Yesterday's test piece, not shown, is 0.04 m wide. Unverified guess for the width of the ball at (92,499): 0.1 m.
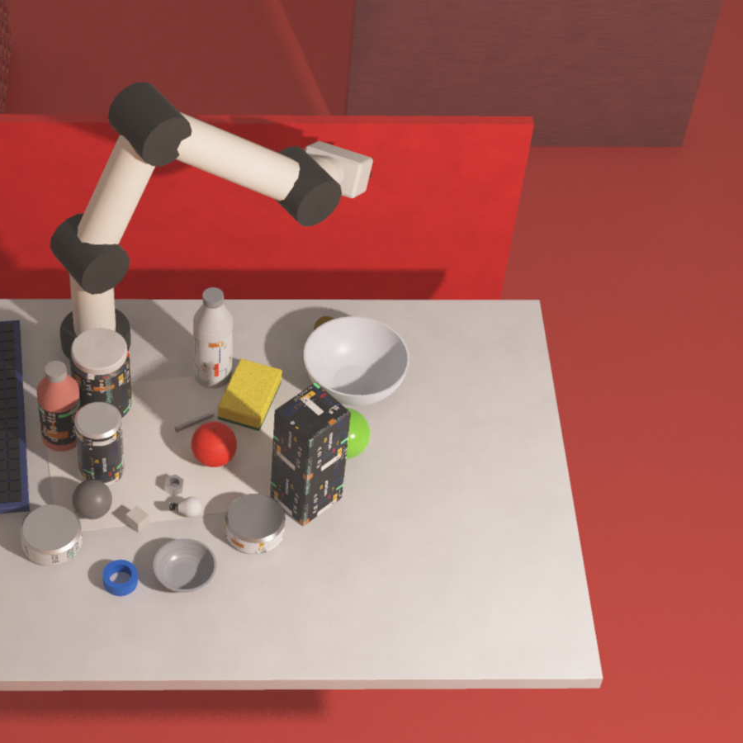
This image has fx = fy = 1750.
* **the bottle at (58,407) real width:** 0.06 m.
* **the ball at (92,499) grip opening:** 0.06 m.
